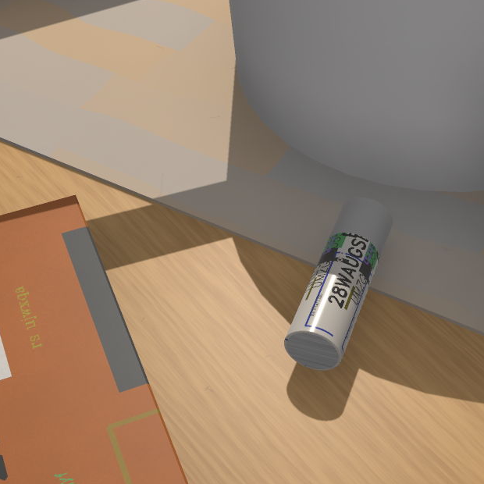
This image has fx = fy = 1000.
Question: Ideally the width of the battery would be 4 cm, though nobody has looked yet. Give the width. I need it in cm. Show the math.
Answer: Depth ~ 35.9 cm
Endpoints: (314, 272), (366, 293)
Apparent size = sqrt((366 - 314)**2 + (293 - 272)**2) = 56 px
Actual size = depth * apparent size / focal length = 35.9 * 56 / 1000 = 2.0 cm
